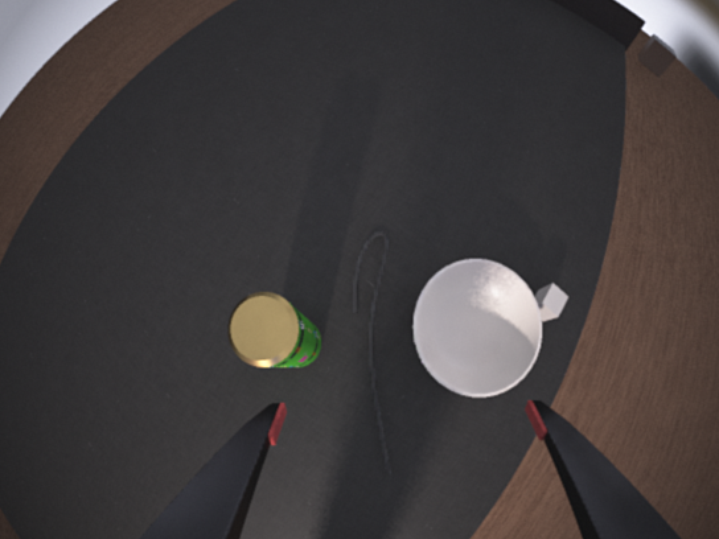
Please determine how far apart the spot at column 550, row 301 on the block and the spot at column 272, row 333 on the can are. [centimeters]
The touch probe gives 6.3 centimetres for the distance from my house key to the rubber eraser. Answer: approximately 29.2 centimetres
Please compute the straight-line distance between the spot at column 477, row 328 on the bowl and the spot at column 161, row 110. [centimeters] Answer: approximately 61.5 centimetres
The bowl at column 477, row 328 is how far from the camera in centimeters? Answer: approximately 33.7 centimetres
